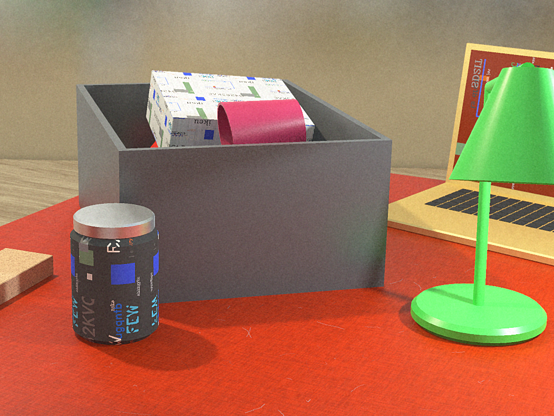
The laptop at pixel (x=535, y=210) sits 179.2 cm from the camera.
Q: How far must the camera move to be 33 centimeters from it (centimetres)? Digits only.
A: 146.2
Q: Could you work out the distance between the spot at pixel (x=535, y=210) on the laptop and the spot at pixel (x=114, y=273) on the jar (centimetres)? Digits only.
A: 83
